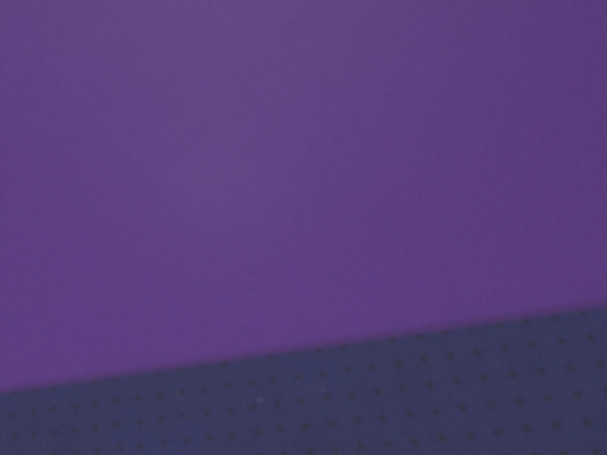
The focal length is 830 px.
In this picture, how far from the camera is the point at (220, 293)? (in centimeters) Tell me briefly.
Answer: Around 45.3 centimeters.
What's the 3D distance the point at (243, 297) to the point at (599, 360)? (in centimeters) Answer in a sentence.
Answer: They're about 16.5 centimeters apart.
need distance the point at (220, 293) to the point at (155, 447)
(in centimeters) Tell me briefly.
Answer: Somewhere around 8.7 centimeters.
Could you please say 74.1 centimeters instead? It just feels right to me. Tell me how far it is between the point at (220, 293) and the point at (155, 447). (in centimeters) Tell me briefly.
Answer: Close to 8.7 centimeters.
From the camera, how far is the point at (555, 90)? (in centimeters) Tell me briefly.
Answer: Around 46.8 centimeters.
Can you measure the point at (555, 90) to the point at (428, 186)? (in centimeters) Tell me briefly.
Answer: Straight line: 8.1 centimeters.
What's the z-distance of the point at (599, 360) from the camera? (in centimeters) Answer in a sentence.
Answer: I'd say 41.6 centimeters.
